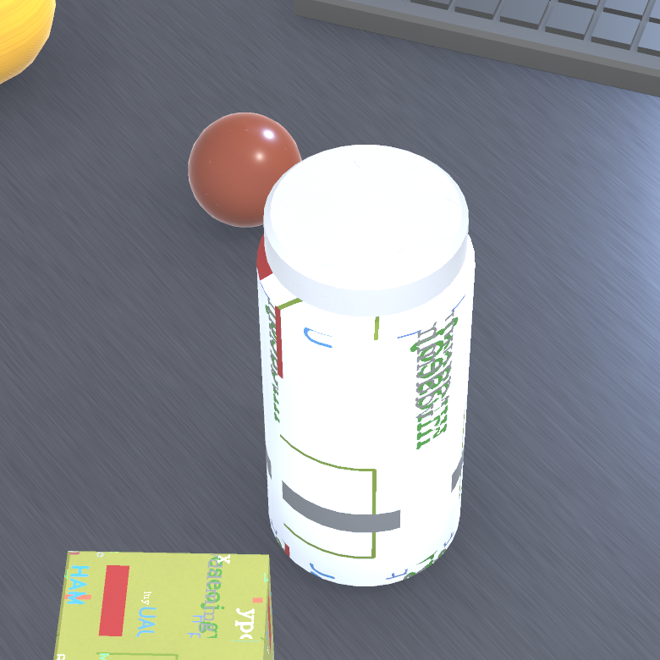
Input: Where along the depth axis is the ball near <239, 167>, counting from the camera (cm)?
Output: 79.7 cm
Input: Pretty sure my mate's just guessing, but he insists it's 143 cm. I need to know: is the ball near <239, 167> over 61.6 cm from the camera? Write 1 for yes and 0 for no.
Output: 1
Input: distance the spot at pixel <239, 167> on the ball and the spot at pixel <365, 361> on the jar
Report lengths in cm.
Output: 18.8 cm
